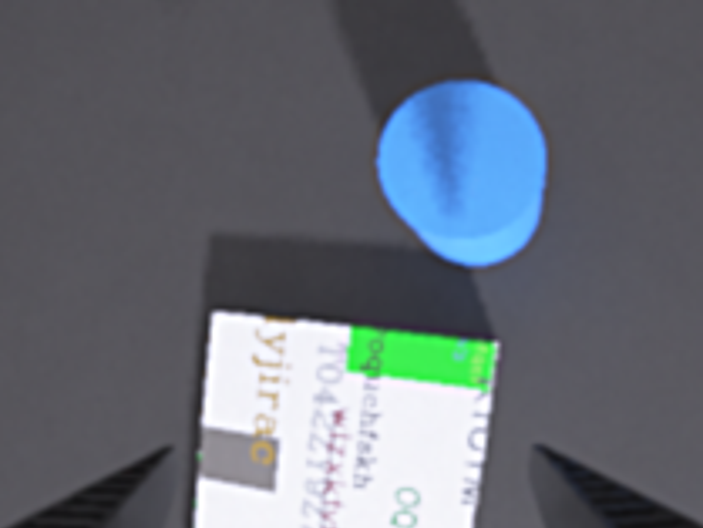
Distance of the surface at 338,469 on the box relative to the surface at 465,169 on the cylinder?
~118 millimeters
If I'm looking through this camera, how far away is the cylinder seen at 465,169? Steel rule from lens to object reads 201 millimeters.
201 millimeters
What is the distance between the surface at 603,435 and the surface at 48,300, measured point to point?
~266 millimeters
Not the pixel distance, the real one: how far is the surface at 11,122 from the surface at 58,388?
~152 millimeters
